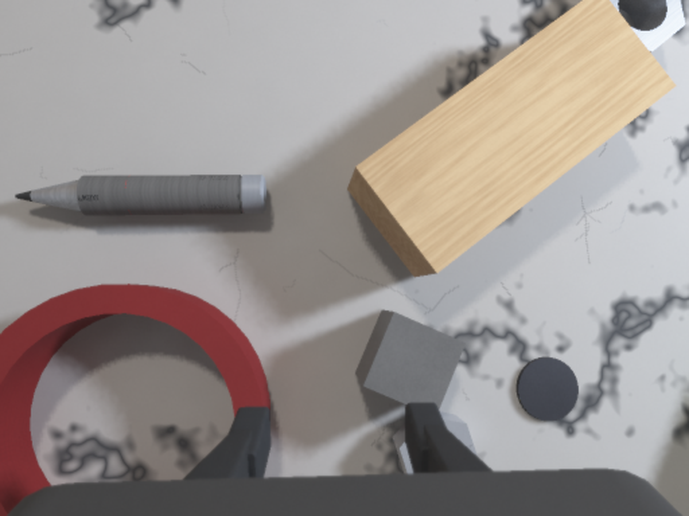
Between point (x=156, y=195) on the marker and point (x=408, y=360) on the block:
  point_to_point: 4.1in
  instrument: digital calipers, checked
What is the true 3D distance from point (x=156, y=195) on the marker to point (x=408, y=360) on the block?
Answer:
4.1in
